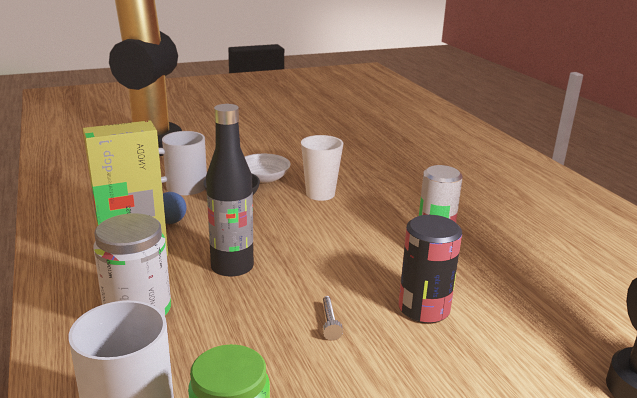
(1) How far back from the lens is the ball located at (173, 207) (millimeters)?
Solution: 966 mm
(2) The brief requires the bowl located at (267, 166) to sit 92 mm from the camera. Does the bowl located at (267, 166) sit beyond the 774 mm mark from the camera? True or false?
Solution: true
